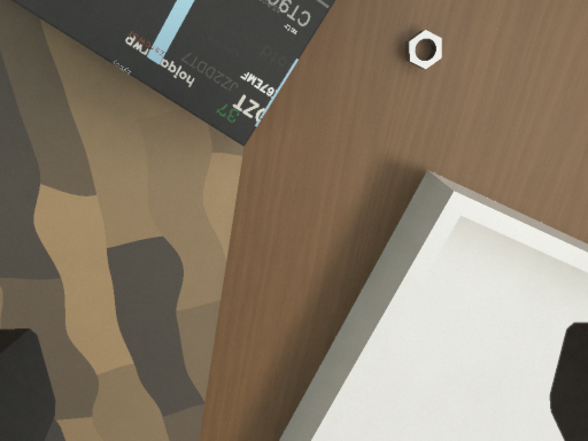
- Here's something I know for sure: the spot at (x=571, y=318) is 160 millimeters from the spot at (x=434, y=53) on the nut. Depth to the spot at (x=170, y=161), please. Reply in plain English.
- The camera is 237 millimeters from the spot at (x=170, y=161).
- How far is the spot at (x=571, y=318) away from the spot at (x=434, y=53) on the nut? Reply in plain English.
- It comes to 160 millimeters.
